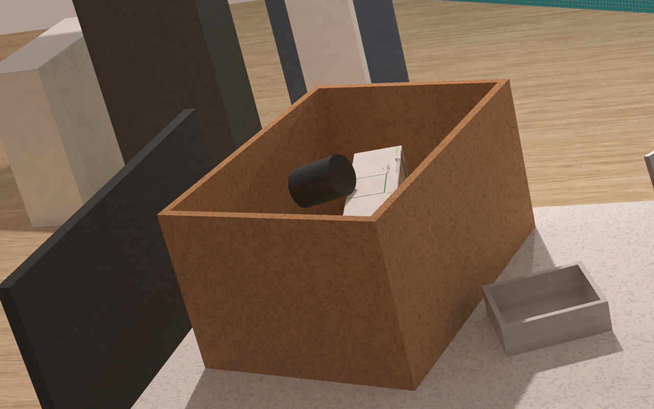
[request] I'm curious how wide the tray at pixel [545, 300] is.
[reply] around 0.14 meters
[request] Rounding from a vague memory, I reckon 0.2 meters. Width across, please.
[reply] around 0.14 meters
